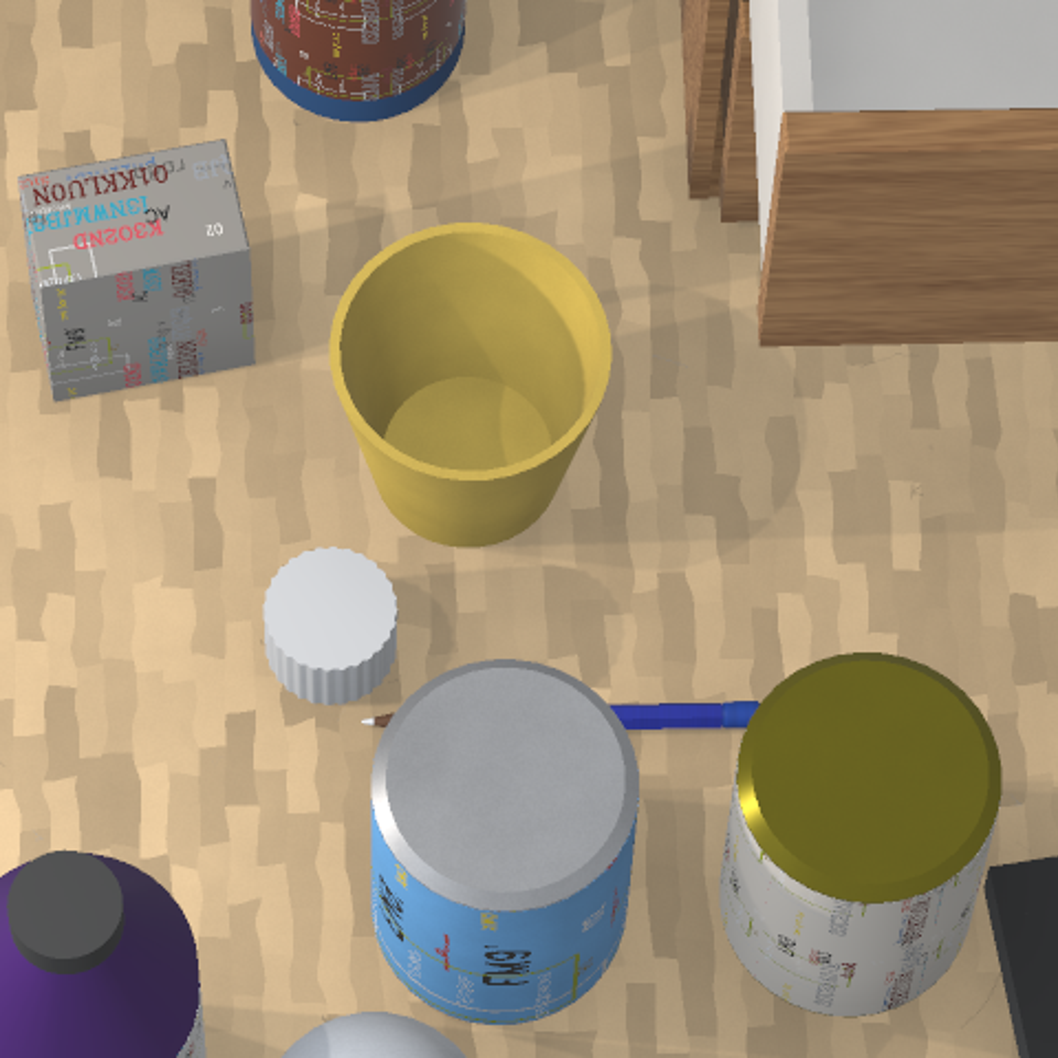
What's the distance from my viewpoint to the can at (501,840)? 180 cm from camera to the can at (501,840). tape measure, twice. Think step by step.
Depth = 180.0 cm, as given
No estimate is needed, so the answer is 180.0 cm.
